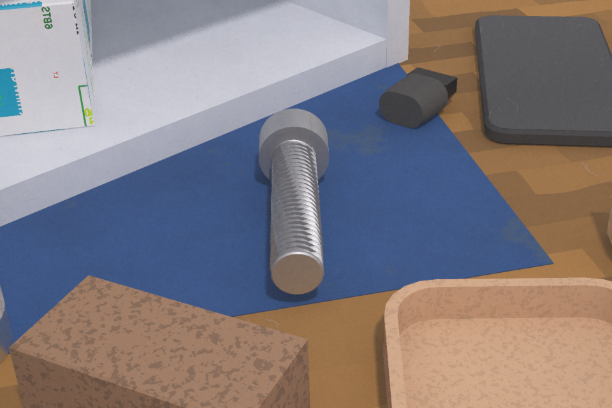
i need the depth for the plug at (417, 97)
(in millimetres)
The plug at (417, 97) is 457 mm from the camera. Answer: 457 mm
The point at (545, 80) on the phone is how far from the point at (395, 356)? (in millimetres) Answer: about 241 mm
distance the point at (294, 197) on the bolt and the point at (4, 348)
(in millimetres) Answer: about 121 mm
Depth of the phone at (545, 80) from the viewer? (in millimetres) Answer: about 490 mm
